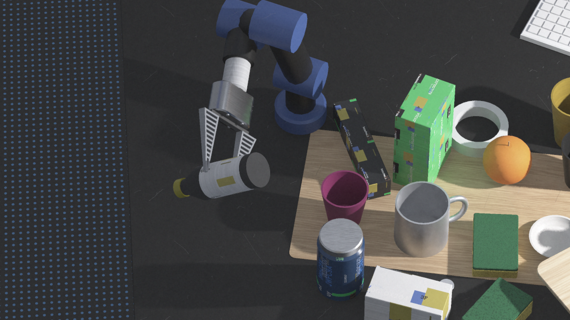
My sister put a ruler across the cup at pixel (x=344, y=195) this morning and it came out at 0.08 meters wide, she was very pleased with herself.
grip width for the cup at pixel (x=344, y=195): 0.08 meters
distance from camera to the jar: 4.65 meters
